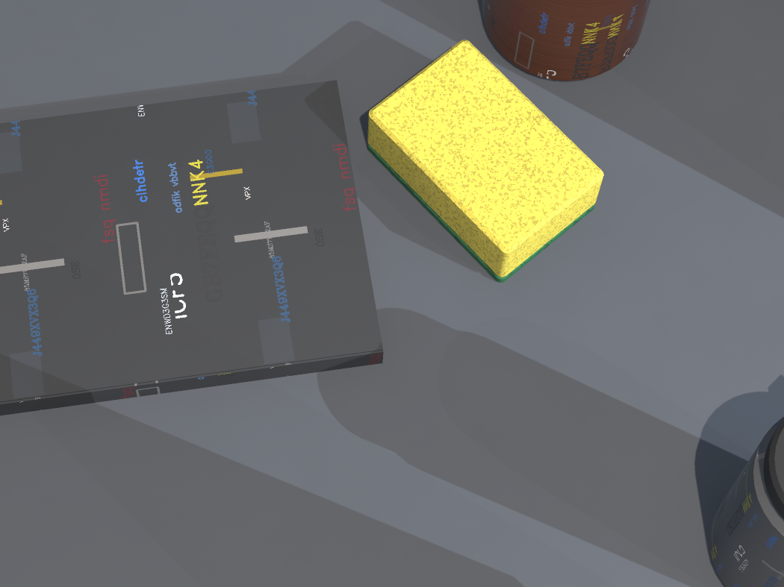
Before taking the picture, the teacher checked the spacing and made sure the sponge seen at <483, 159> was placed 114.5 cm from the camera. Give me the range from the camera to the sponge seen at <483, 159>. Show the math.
Distance: about 114.5 cm (as stated)
No estimate is needed, so the answer is 114.5 cm.
